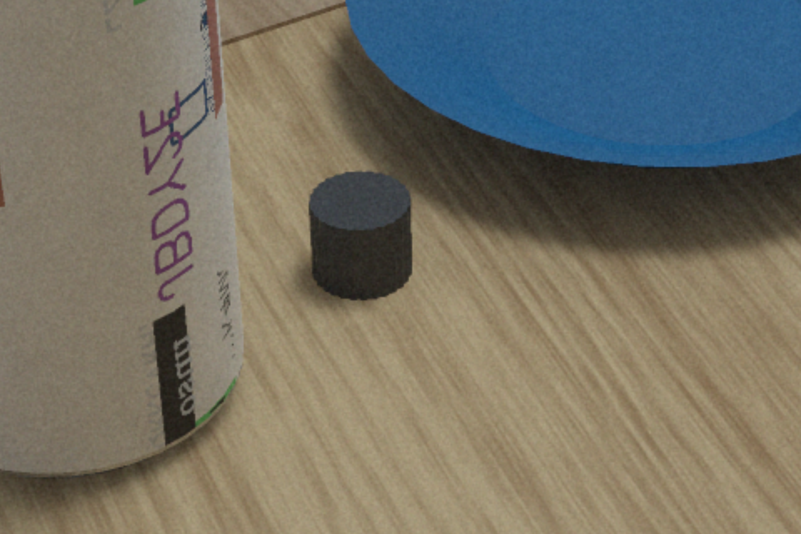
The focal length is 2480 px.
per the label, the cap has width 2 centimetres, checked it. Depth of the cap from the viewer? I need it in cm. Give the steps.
Real size = 2.0 cm (given)
Edge pixels: (311, 235), (411, 235)
Apparent size = 411 − 311 = 100 px
Depth = focal length × real size ÷ apparent size = 2480 × 2.0 ÷ 100 = 49.6 cm
